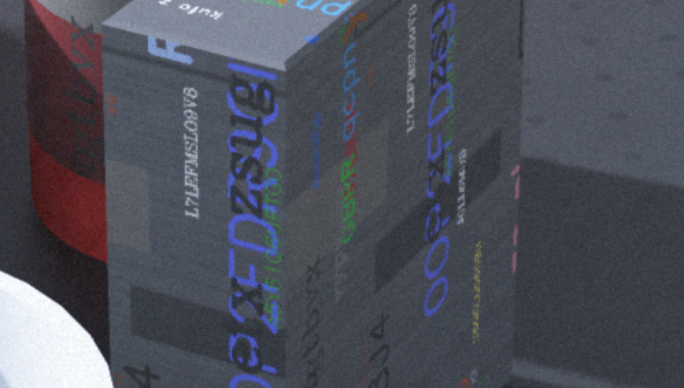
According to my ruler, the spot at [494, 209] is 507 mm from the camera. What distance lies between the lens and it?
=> The depth is 507 mm.
